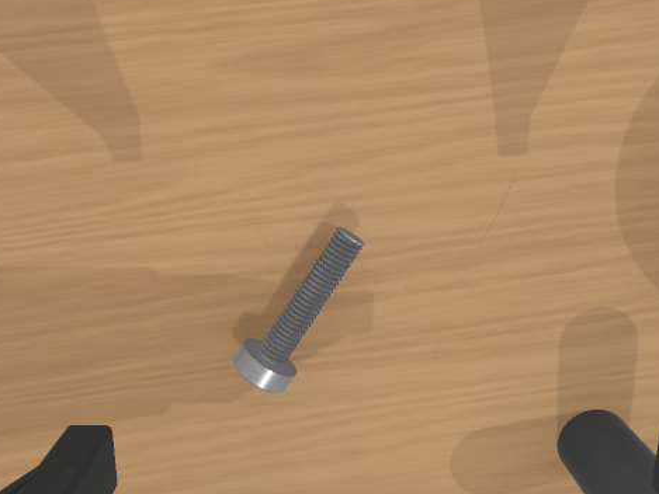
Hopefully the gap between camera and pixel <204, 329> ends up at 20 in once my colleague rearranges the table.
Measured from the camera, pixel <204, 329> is 8.3 in away.
